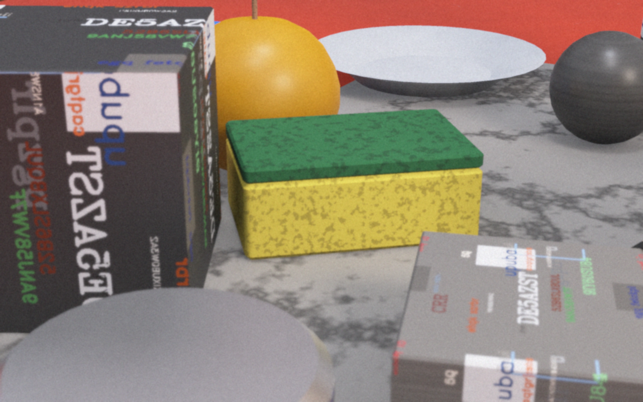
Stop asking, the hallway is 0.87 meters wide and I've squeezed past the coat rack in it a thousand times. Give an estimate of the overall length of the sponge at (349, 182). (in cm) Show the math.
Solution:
Depth ≈ 39.2 cm
Endpoints: (228, 190), (481, 176)
Span in the image = √((481 − 228)² + (190 − 176)²) = 253 px
Focal length ≈ 990 px
Actual span = depth × span in the image ÷ focal length = 39.2 × 253 ÷ 990 = 10.0 cm
